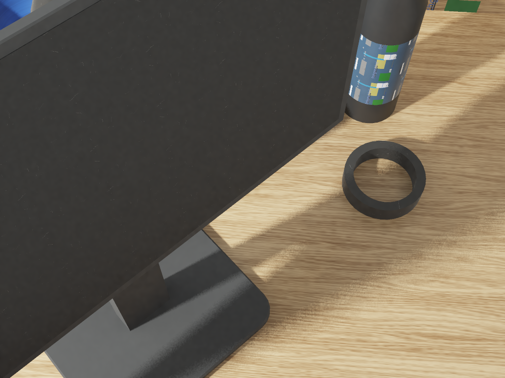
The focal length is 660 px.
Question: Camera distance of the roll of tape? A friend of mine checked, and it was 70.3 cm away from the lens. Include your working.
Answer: Distance from the camera: about 70.3 cm (as stated)
There's nothing to calculate: the depth is 70.3 cm.
